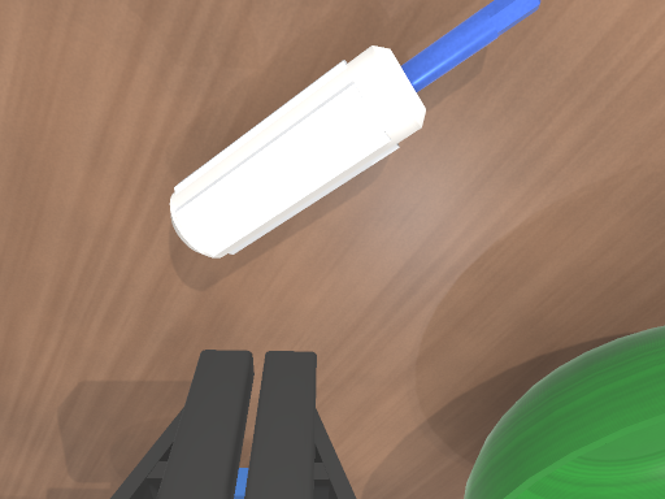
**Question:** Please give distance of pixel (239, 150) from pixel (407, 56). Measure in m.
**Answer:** ~0.048 m.

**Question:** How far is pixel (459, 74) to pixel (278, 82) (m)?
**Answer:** ~0.047 m.

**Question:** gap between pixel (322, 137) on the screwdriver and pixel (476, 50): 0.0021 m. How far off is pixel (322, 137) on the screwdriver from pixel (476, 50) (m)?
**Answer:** It looks closer to 0.039 m, so I'd double-check that 0.0021 m.

